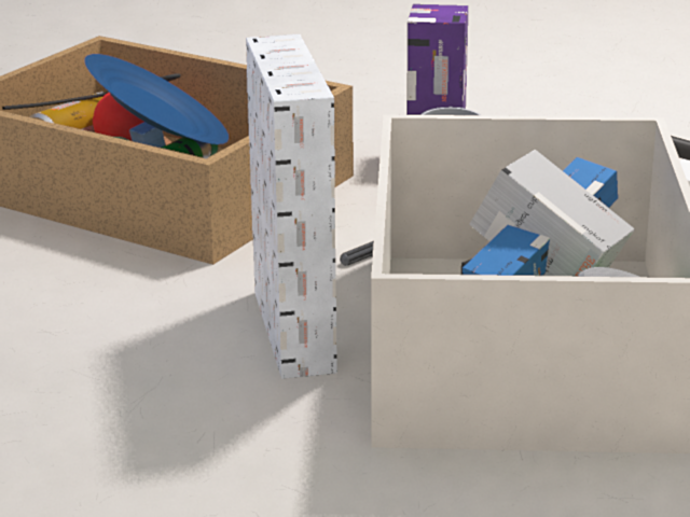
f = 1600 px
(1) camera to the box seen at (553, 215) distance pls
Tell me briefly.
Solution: 1.51 m, roughly.
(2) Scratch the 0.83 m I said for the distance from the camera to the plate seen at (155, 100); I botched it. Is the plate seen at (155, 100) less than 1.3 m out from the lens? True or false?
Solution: false
